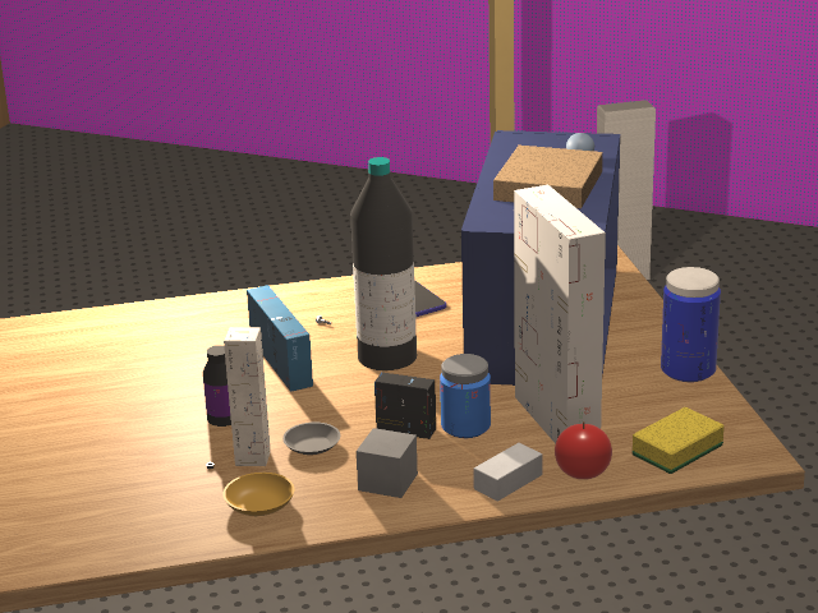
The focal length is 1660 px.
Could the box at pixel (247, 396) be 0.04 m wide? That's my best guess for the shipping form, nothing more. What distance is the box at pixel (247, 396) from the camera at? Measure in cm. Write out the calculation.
Real size: about 4.7 cm
Opposite edges: (229, 398), (265, 395)
Size in pixels = sqrt((265 - 229)^2 + (398 - 395)^2) = 36 px
Depth = focal length * real size / size in pixels = 1660 * 4.7 / 36 = 216.7 cm
